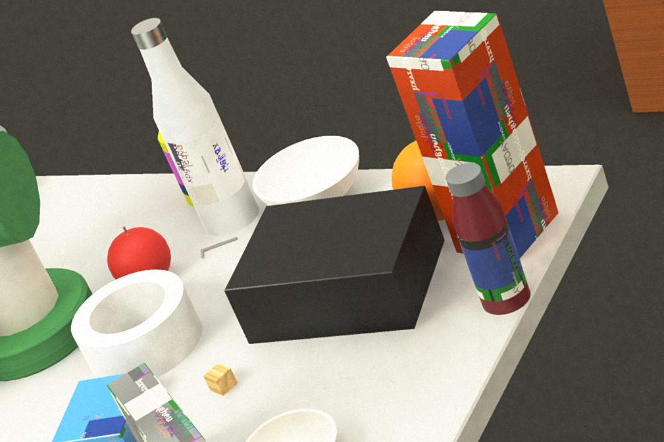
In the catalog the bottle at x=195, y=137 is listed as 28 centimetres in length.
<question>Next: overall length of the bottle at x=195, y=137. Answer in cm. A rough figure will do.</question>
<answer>28</answer>
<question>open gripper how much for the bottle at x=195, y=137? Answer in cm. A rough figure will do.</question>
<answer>7</answer>
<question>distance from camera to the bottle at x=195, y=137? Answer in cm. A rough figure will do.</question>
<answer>181</answer>
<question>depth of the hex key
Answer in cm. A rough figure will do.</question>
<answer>187</answer>
